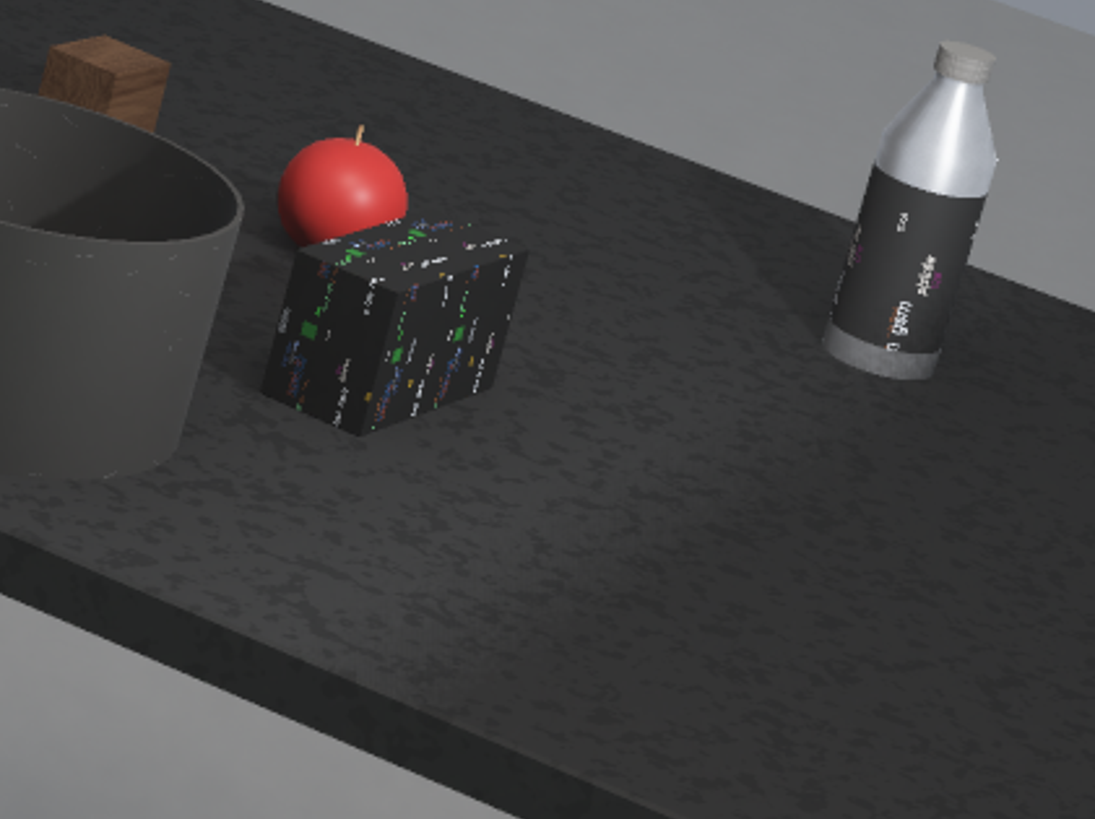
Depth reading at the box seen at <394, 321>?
~2.46m.
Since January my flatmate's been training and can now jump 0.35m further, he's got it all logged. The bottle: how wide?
~0.06m.
